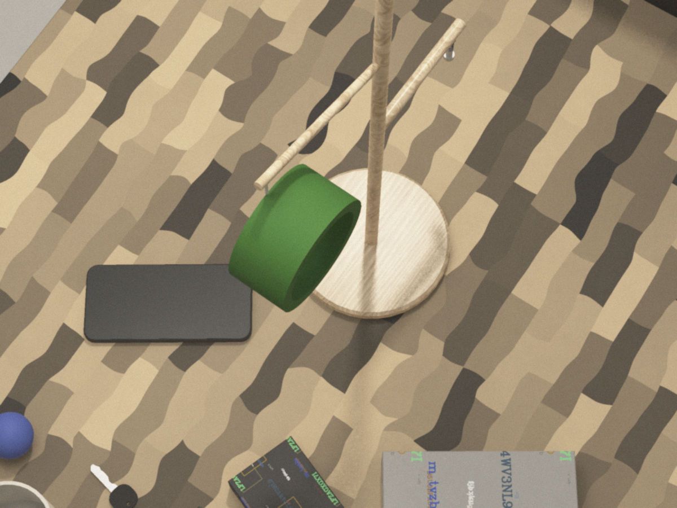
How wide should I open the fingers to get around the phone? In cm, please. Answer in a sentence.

The span of the phone from edge to edge is 7.7 centimetres.

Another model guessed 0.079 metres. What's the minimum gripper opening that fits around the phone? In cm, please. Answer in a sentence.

Width-wise, the phone comes in at 7.7 centimetres.

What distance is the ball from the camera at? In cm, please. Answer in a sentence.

The depth of the ball is 131.2 centimetres.

